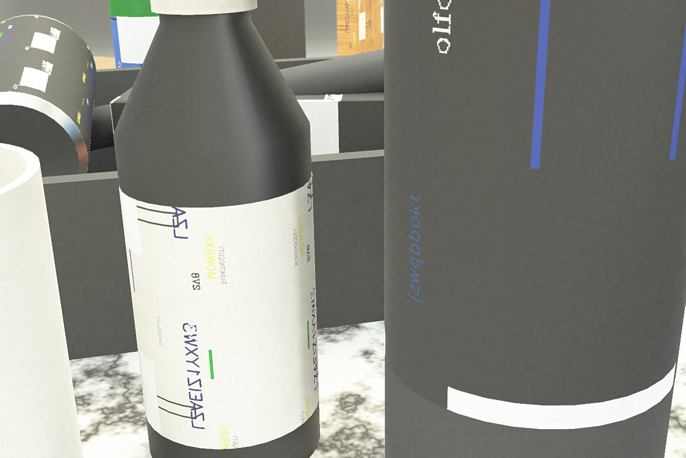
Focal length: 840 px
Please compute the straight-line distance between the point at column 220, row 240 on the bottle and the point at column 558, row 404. About 0.101 meters apart.
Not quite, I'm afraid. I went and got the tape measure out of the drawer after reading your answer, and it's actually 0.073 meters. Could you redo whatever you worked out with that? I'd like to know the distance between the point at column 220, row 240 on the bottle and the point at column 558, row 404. 0.073 meters
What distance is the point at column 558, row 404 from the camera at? That's 0.159 meters.
